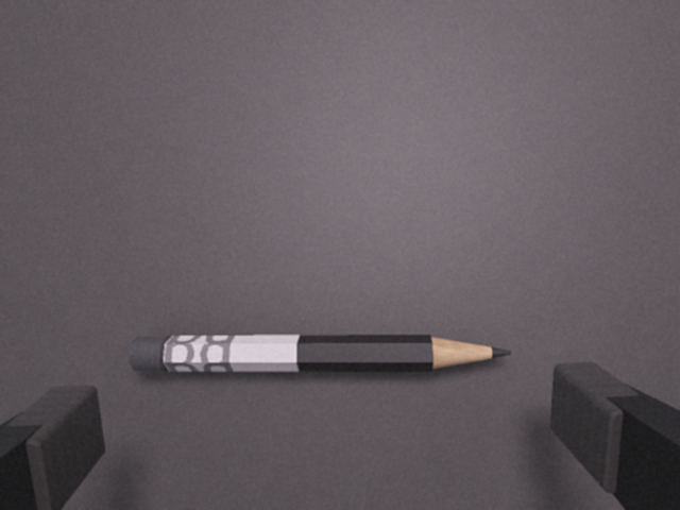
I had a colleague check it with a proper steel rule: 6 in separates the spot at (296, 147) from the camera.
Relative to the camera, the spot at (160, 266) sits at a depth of 6 in.
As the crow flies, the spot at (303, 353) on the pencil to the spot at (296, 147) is 3 in.
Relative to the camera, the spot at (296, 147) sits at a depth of 6 in.
